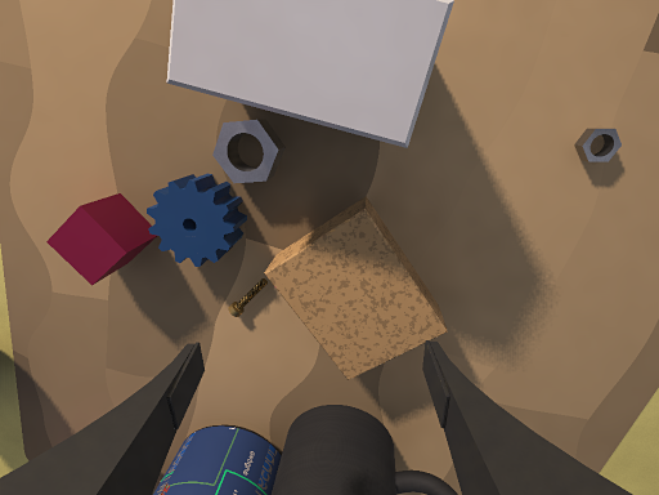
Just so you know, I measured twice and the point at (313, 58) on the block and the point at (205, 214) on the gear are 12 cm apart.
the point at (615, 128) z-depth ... 20 cm
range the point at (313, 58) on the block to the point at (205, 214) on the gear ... 12 cm
